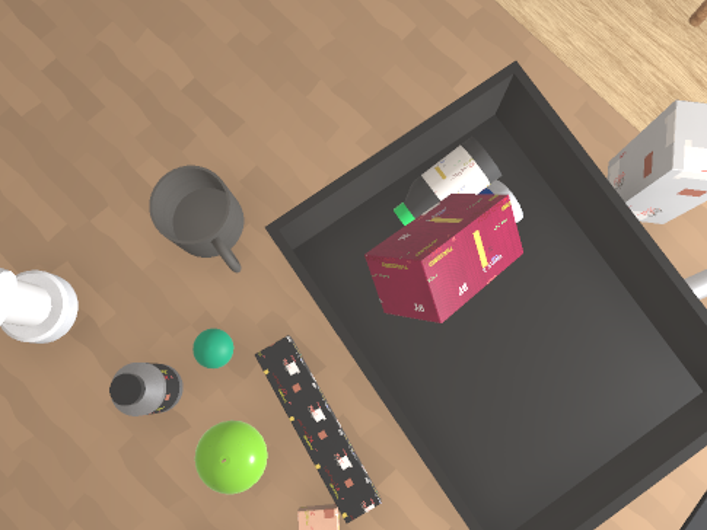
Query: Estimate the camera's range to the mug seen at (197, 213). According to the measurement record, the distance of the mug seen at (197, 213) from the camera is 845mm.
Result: 845mm
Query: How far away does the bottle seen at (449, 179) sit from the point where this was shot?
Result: 760mm
